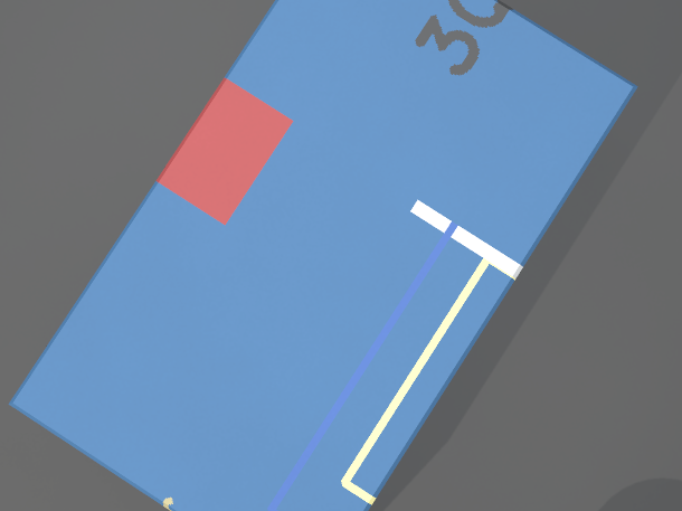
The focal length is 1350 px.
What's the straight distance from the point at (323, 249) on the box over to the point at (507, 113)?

4.6 cm

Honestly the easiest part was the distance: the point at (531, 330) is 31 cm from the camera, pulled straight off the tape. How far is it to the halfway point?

15.5 cm

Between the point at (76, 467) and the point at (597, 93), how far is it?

14.6 cm

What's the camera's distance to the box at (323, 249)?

27.2 cm

